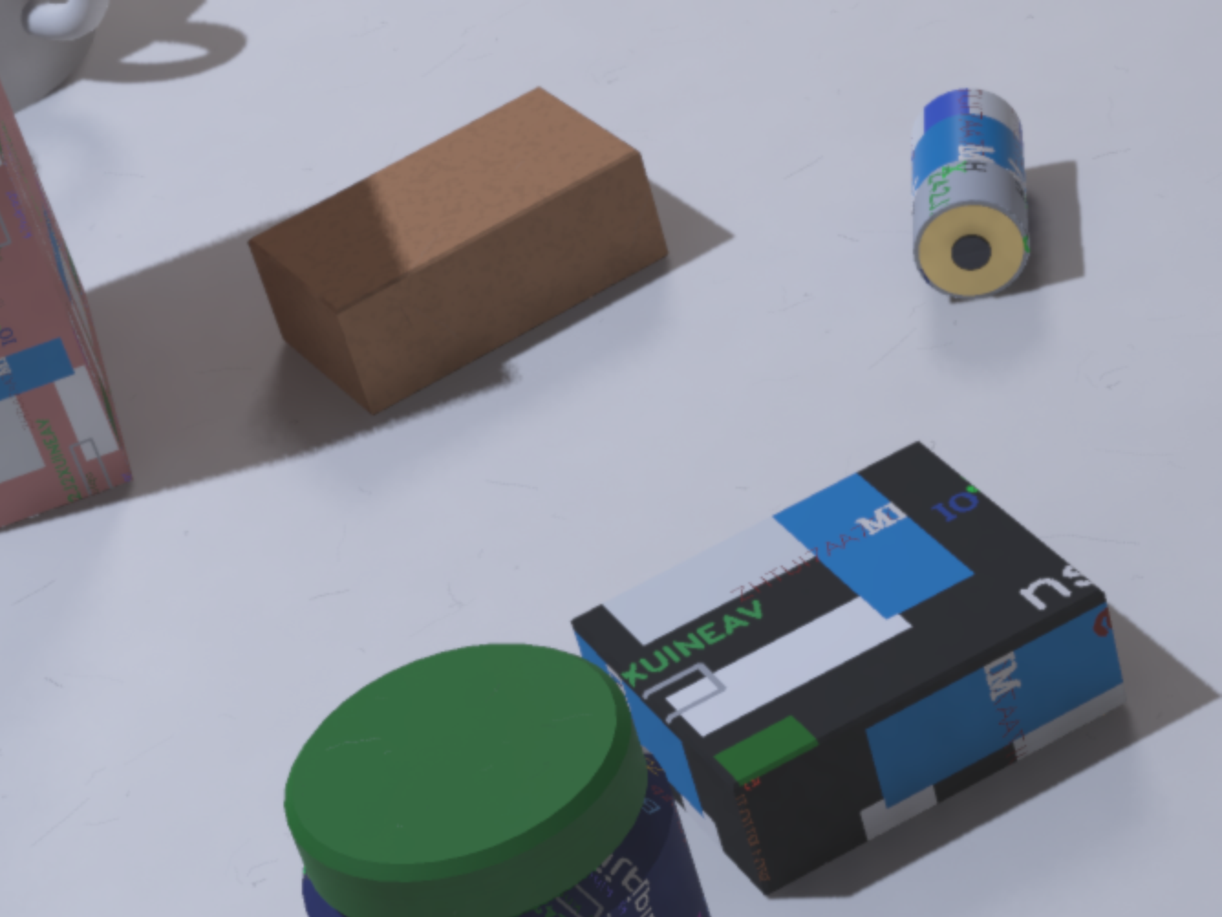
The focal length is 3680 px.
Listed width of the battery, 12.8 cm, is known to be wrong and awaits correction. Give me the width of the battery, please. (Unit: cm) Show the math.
Distance from the camera ≈ 83.1 cm
Opposite edges: (913, 195), (1025, 192)
Span in the image = √((1025 − 913)² + (195 − 192)²) = 112 px
Actual span = distance from the camera × span in the image ÷ focal length = 83.1 × 112 ÷ 3680 = 2.5 cm
